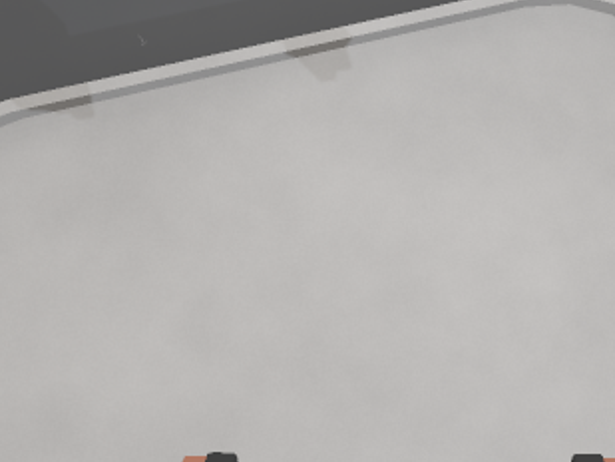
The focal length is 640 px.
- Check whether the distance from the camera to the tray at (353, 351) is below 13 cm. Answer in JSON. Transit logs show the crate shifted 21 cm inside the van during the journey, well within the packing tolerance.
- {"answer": false}
